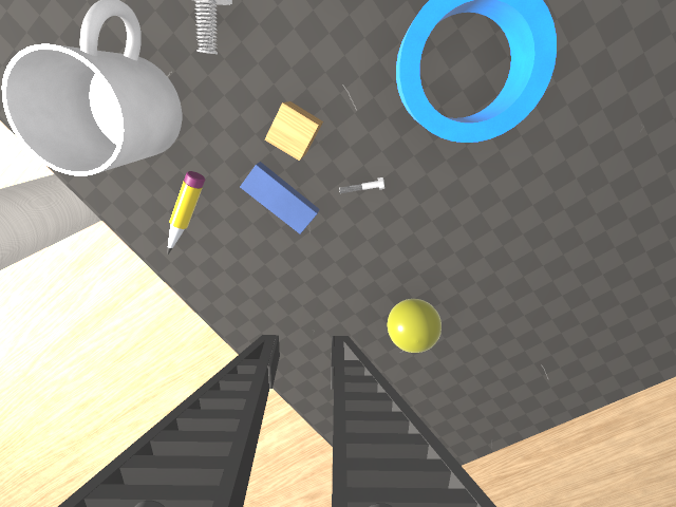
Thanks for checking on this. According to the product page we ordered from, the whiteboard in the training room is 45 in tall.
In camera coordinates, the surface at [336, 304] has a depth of 16 in.
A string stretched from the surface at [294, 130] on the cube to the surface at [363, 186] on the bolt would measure 3 in.
